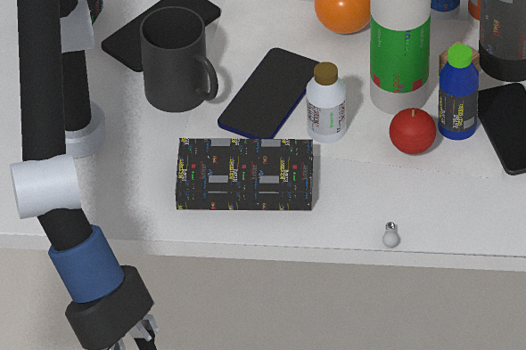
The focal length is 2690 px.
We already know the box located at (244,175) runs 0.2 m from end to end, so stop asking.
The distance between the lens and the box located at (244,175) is 3.97 m.
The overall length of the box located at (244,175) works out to 0.2 m.
